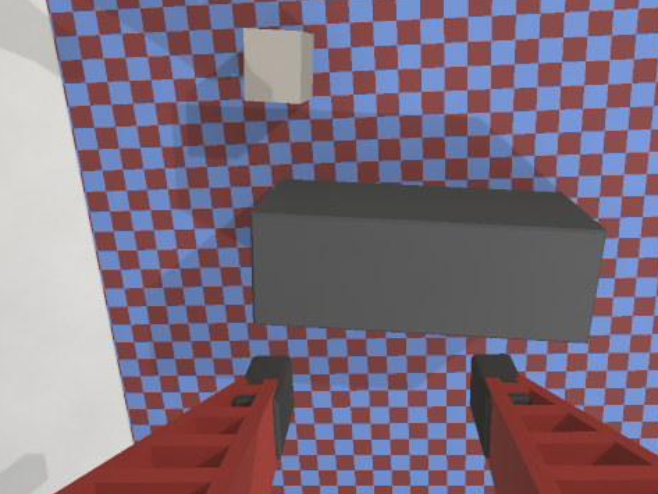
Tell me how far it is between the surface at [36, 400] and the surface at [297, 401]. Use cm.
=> 13.6 centimetres
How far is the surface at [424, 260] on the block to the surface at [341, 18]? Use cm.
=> 10.6 centimetres
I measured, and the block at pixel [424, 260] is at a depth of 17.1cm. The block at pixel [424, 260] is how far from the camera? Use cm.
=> 17.1 centimetres
